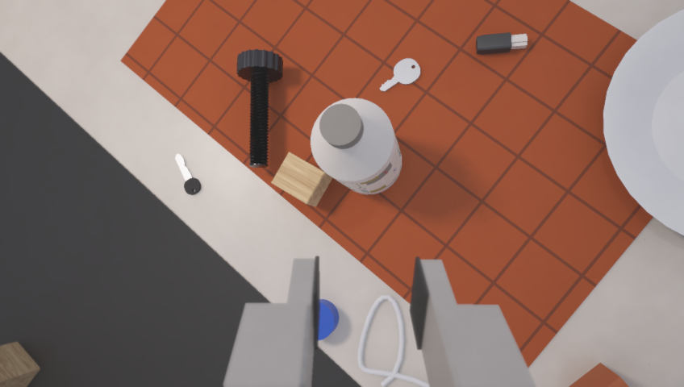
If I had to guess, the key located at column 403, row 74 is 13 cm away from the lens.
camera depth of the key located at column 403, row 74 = 45 cm
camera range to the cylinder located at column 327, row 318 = 42 cm
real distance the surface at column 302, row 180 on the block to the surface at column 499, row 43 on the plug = 24 cm
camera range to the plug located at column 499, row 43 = 43 cm
